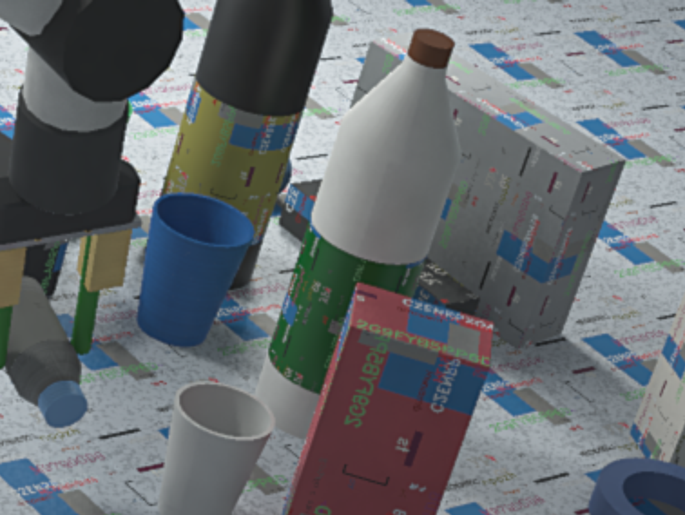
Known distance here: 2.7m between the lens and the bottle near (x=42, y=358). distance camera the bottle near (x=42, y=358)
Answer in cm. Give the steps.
Distance from the camera ~ 270.0 cm (given)
There's nothing to calculate: the depth is 270.0 cm.
